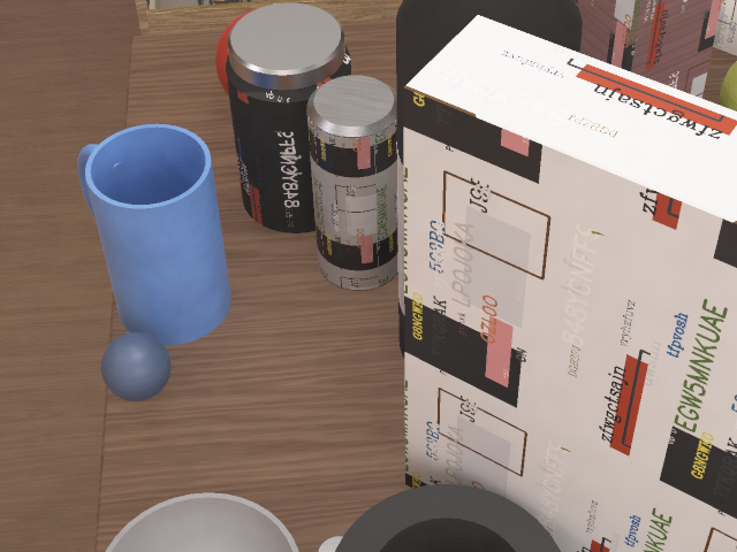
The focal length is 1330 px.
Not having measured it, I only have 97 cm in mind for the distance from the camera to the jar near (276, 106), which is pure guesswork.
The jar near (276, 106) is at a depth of 77.7 cm.
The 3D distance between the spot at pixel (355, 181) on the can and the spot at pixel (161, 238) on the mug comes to 11.3 cm.
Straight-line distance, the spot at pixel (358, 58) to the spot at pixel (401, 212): 31.1 cm.
